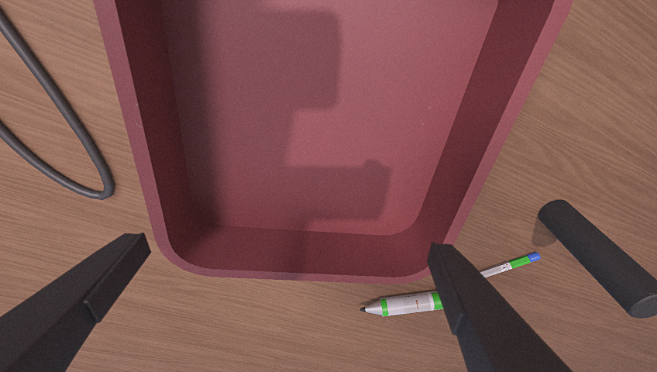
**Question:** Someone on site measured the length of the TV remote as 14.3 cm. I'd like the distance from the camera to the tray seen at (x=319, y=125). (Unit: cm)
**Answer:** 19.2 cm

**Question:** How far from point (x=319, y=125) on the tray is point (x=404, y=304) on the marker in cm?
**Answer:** 19.3 cm

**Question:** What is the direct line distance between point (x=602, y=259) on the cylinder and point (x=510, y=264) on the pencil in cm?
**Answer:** 8.3 cm

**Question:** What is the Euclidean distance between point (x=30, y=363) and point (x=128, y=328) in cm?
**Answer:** 30.2 cm

